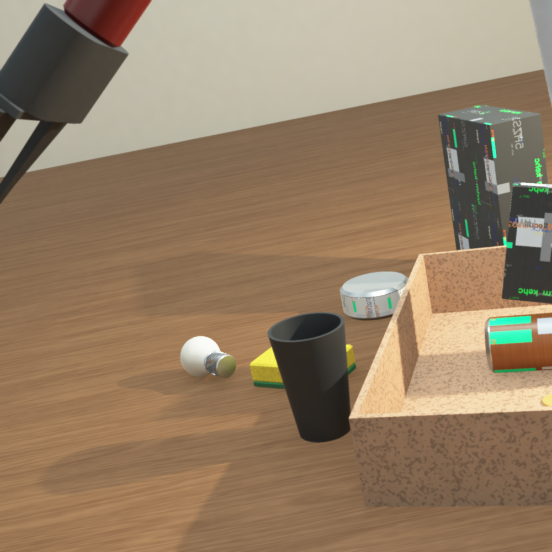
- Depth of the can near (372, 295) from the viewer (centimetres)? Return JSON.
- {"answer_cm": 103.3}
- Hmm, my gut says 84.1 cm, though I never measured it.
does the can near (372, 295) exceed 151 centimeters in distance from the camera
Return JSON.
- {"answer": false}
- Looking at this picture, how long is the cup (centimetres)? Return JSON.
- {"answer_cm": 11.5}
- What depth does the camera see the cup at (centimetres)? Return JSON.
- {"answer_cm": 75.1}
